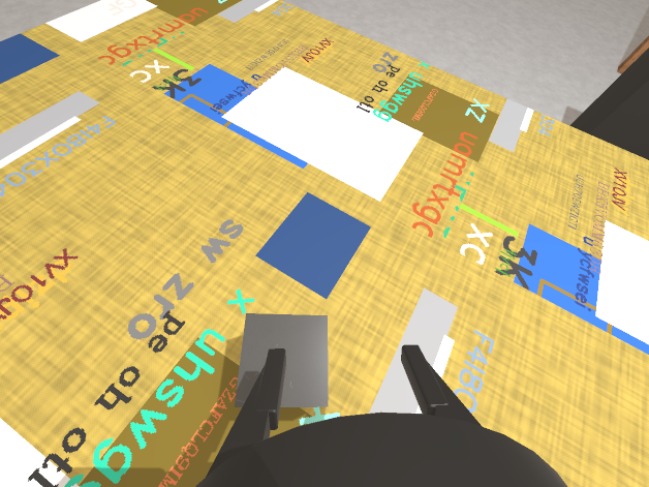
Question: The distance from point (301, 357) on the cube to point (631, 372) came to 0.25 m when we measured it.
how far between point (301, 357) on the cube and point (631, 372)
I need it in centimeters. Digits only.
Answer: 25

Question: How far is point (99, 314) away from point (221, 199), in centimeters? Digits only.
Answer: 11.9

